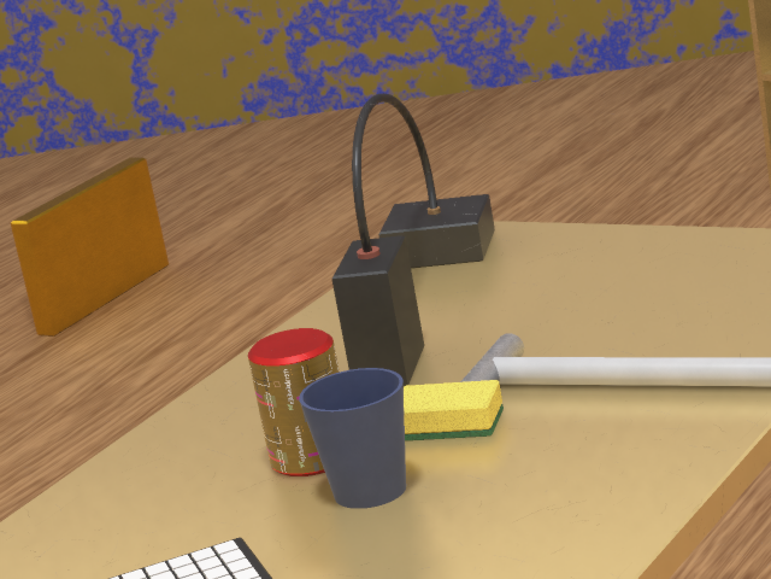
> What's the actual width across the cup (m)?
0.07
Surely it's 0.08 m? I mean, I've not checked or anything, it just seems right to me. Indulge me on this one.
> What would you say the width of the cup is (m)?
0.07
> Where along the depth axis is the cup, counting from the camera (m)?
1.74
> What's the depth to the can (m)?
1.82
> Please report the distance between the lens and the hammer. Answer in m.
1.9
